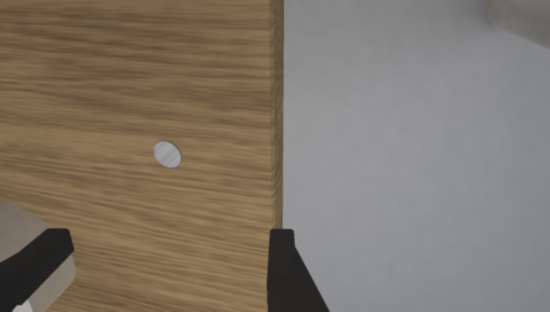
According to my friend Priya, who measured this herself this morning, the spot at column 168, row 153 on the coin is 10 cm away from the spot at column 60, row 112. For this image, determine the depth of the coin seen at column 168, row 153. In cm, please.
27 cm
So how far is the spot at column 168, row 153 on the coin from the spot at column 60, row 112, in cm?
10 cm
